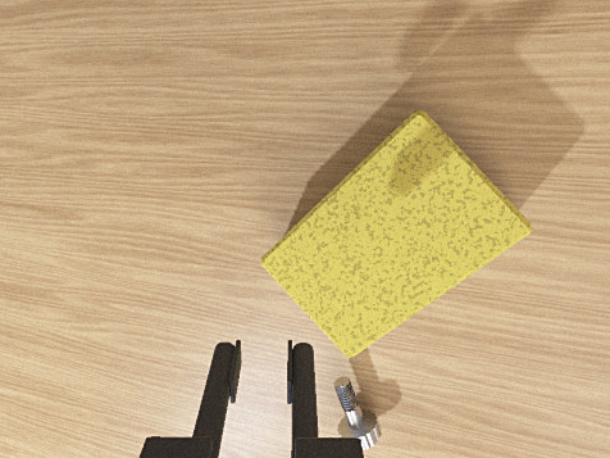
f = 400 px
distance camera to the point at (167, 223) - 0.243 metres
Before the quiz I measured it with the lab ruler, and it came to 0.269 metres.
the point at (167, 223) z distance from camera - 0.269 metres
